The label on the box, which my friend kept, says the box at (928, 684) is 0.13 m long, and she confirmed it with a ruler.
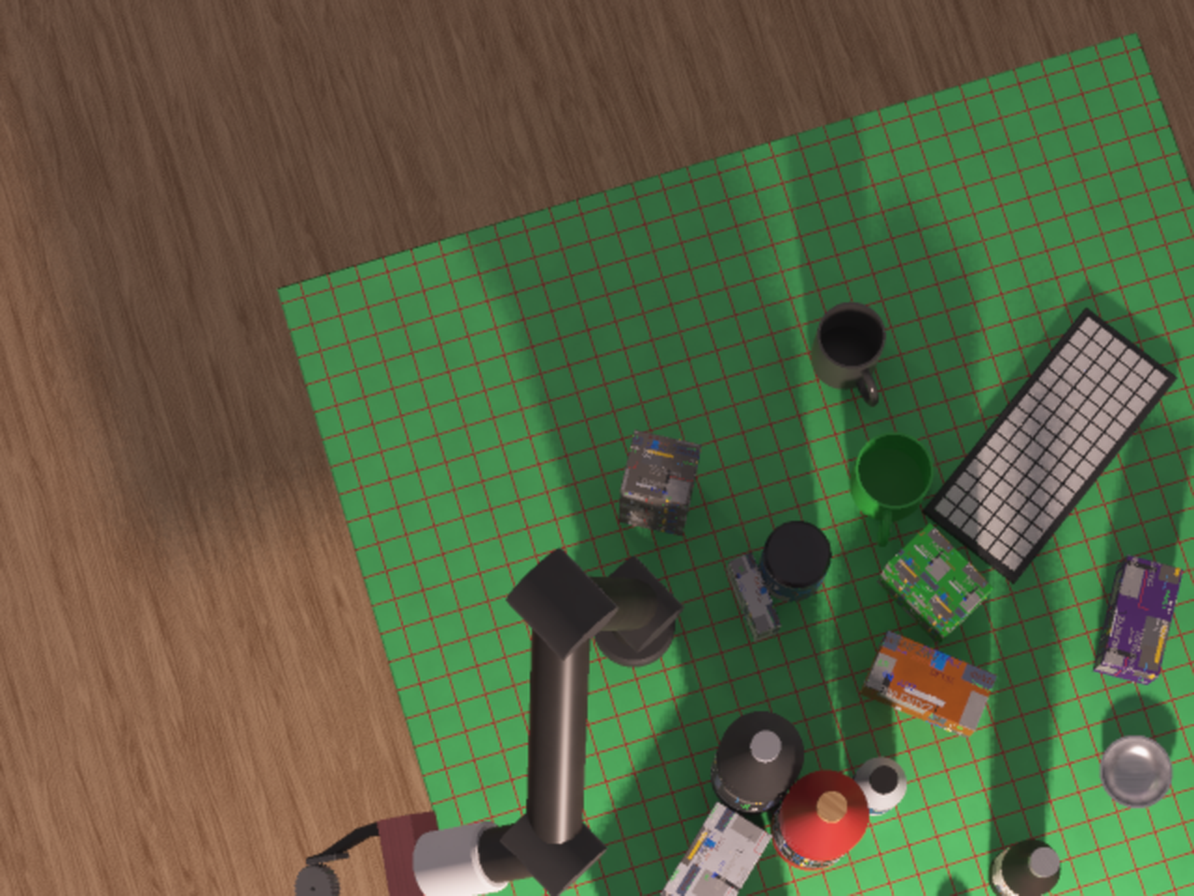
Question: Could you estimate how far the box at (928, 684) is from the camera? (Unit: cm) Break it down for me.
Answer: Actual size = 13.0 cm, as given
Edges: (874, 662), (983, 707)
Size in the image = √((983 − 874)² + (707 − 662)²) = 118 px
Focal length ≈ 3180 px
Distance = focal length × actual size / size in the image = 3180 × 13.0 / 118 = 350.3 cm
